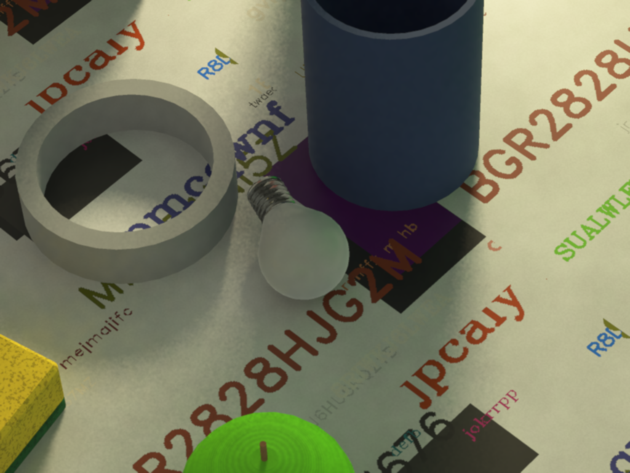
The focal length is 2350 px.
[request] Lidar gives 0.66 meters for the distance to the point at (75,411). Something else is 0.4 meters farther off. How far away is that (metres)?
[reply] 1.06 meters
